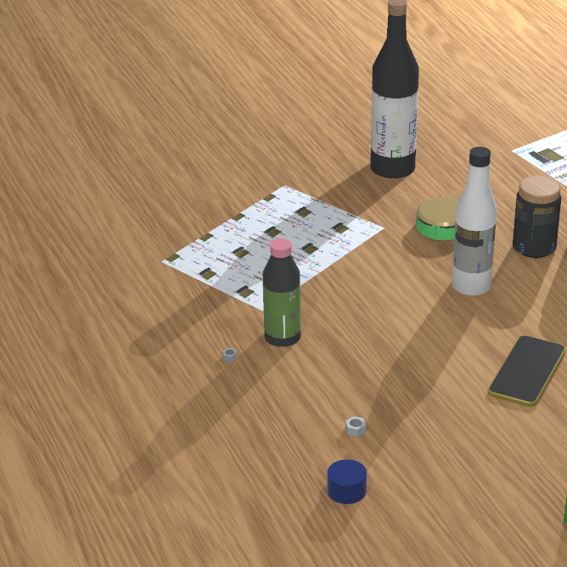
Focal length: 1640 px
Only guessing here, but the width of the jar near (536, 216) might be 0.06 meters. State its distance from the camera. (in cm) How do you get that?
True span ≈ 6.6 cm
Edges: (515, 215), (558, 218)
Span in the image = √((558 − 515)² + (218 − 215)²) = 43 px
Depth = focal length × true span ÷ span in the image = 1640 × 6.6 ÷ 43 = 251.7 cm
